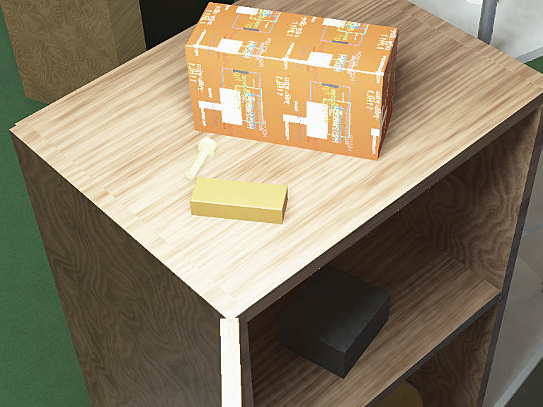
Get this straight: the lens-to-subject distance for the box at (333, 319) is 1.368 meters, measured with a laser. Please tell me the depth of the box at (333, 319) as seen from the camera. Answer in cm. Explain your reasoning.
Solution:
Depth ≈ 136.8 cm (from the question)
There's nothing to calculate: the depth is 136.8 cm.
